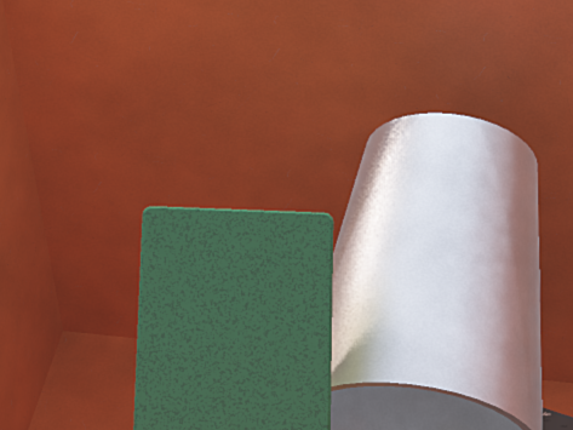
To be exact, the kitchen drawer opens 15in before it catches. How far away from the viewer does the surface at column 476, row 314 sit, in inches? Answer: 32.2in
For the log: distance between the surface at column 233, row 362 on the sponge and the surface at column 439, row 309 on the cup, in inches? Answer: 3in
